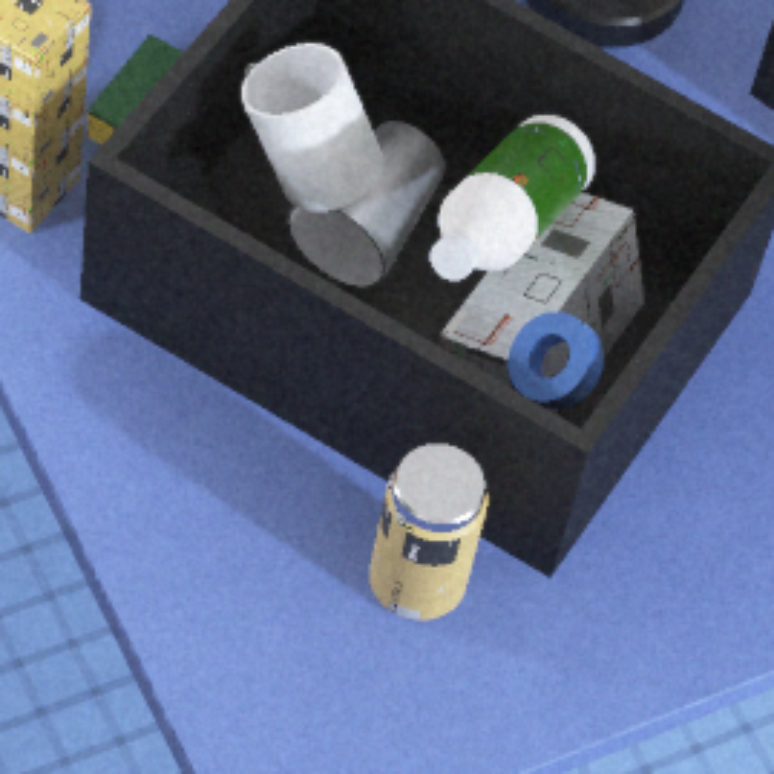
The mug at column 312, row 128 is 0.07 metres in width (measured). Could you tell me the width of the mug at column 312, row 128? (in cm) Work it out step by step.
Physical size = 7.0 cm (as stated)
No estimate is needed, so the answer is 7.0 cm.
